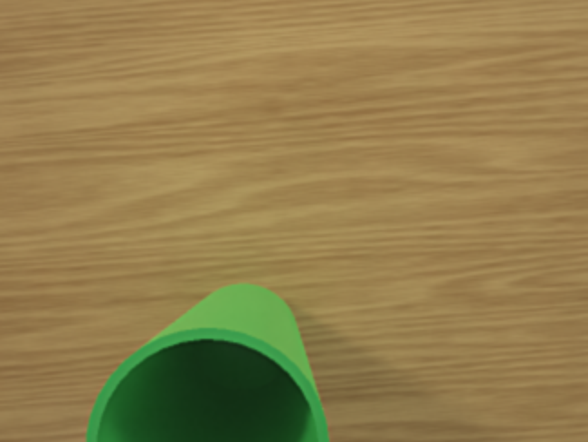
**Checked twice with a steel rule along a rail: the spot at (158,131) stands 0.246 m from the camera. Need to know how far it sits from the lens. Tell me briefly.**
Depth: 0.246 m.

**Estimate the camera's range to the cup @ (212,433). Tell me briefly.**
0.222 m.

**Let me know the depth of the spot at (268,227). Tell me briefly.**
The camera is 0.249 m from the spot at (268,227).

